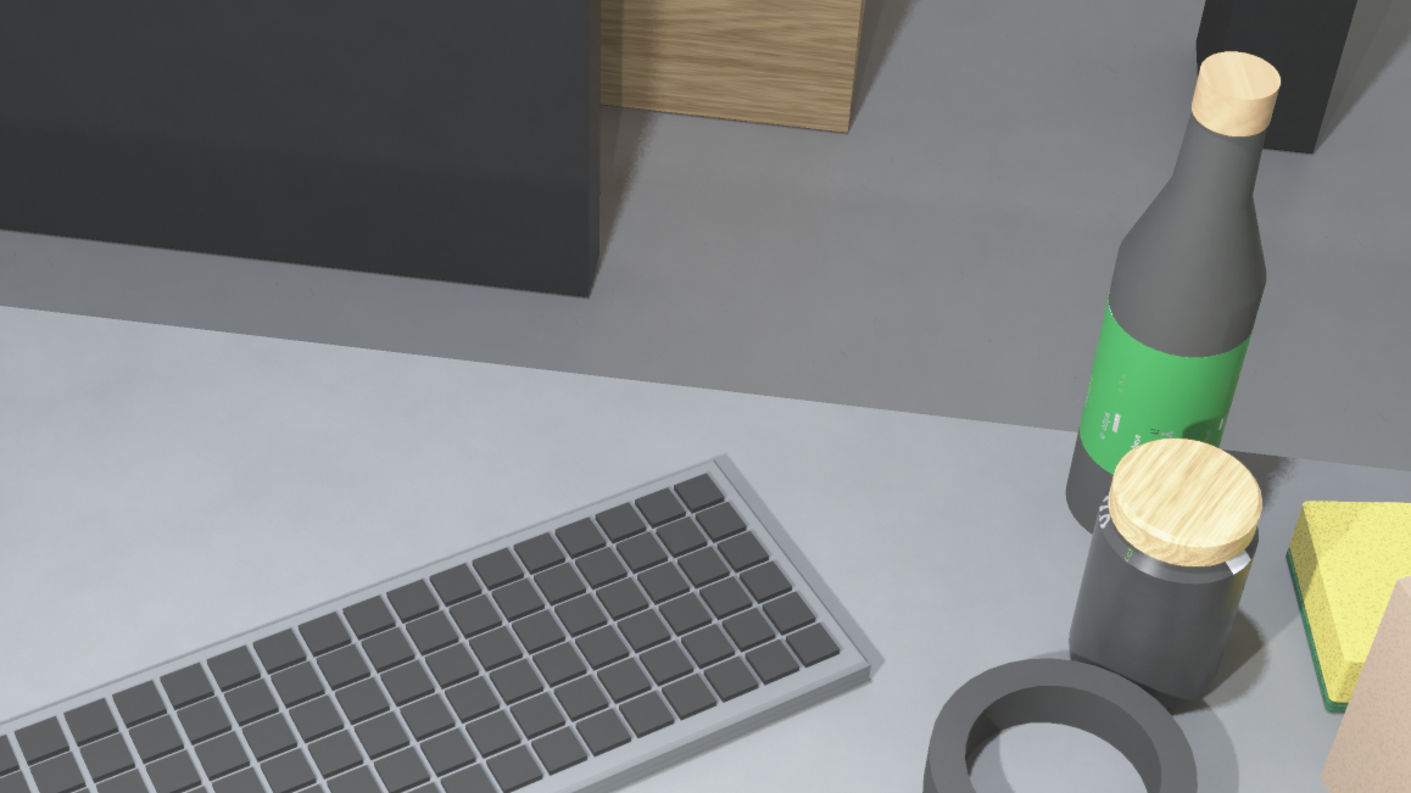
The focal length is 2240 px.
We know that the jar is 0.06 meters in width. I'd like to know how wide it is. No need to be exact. 0.06 meters
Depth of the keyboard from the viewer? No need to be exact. 0.86 meters
